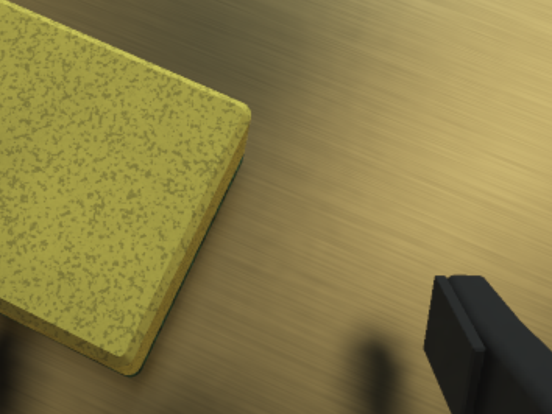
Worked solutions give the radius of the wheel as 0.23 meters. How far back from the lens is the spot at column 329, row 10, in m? 0.231
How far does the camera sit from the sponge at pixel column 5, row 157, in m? 0.173
